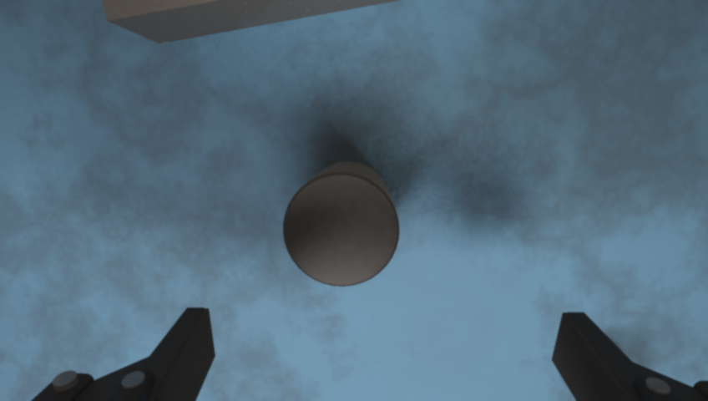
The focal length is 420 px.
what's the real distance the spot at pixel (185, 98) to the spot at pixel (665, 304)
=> ~22.7 cm
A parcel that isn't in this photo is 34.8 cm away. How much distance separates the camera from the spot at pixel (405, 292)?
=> ~18.8 cm
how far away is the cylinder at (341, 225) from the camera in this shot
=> ~13.2 cm
